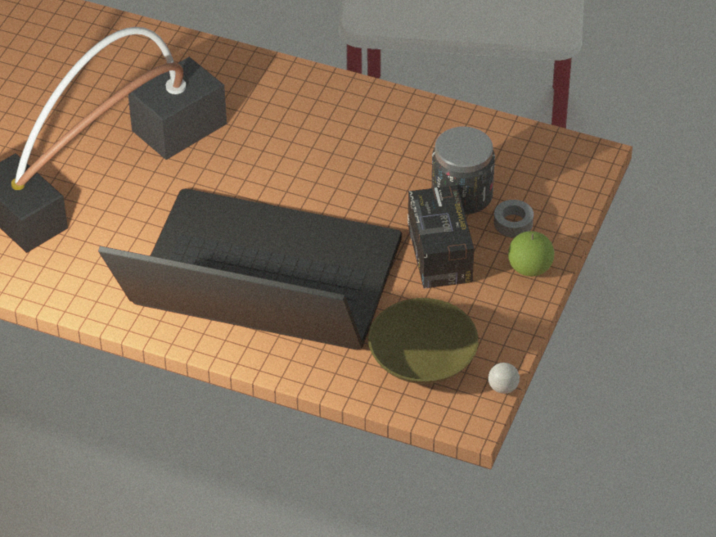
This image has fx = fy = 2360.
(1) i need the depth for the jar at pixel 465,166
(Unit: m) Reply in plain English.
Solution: The range from the camera to the jar at pixel 465,166 is 3.19 meters.
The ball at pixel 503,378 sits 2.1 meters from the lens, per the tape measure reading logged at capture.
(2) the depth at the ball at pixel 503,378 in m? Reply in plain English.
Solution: Relative to the camera, the ball at pixel 503,378 sits at a depth of 2.1 meters.
